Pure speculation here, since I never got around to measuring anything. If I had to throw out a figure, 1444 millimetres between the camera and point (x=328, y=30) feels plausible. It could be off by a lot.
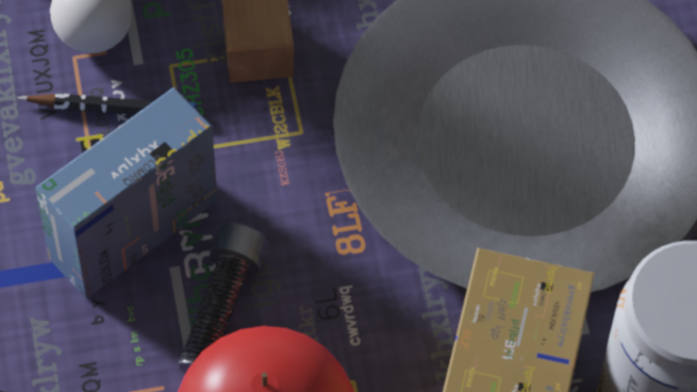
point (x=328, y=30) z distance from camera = 1286 millimetres
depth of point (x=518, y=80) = 1269 millimetres
